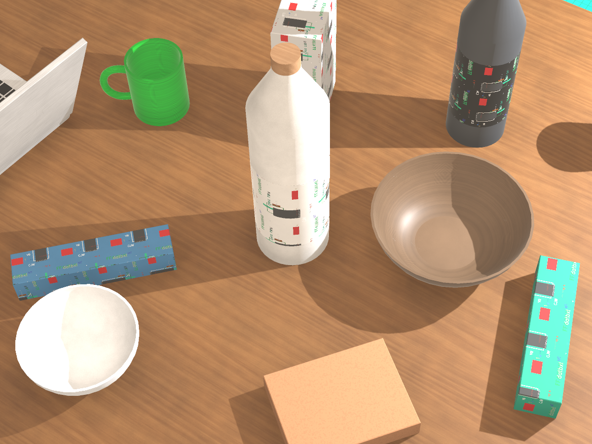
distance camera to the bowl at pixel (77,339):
1226 mm
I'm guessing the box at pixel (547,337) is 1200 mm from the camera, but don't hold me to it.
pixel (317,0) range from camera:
1301 mm
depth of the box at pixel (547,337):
1177 mm
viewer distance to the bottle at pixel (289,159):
1121 mm
